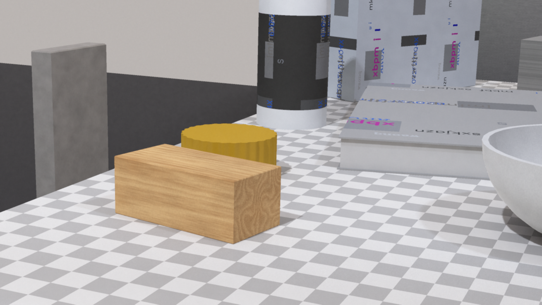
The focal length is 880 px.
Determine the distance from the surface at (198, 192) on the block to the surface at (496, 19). 1.79 meters
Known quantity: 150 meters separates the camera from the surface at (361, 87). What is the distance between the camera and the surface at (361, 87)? That 150 meters doesn't fit this picture. I'd estimate 0.788 meters.
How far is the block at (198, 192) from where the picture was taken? 0.409 meters
